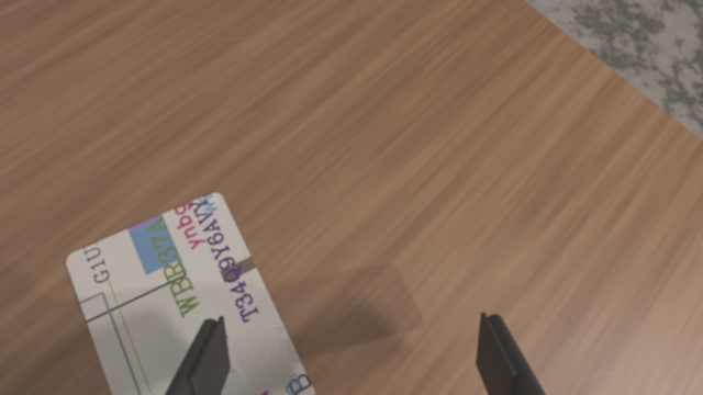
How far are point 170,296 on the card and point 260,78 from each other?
9.1 cm

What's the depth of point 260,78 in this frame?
17.2 cm

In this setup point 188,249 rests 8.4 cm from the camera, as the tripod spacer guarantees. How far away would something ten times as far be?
84 cm

